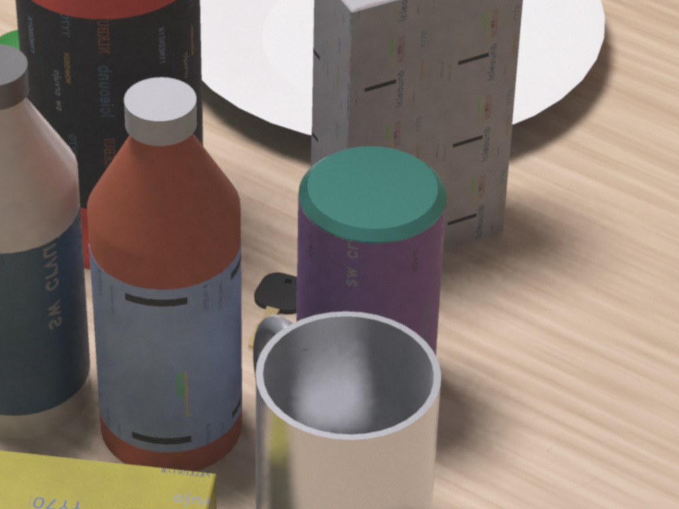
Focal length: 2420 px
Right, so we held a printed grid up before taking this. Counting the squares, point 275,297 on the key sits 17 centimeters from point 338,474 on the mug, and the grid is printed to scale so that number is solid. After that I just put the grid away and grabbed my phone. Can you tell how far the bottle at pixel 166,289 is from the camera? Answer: The depth is 83.5 centimeters.
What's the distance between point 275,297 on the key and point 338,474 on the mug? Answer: 17 centimeters
